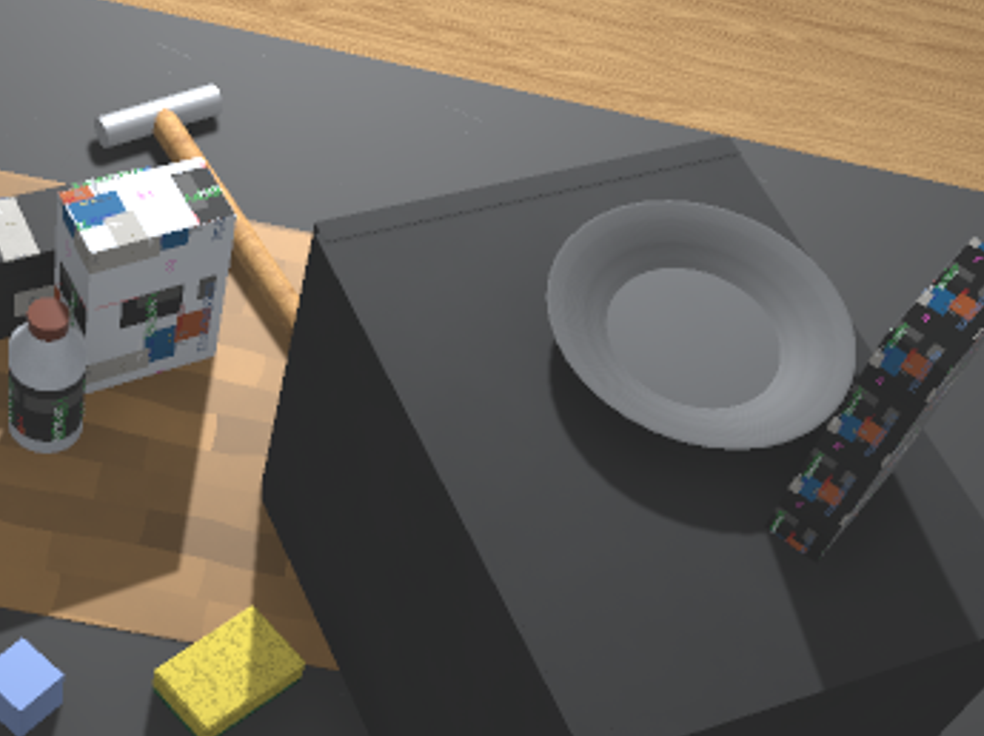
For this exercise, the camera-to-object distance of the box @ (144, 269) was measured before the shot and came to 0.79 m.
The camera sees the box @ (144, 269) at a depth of 0.79 m.
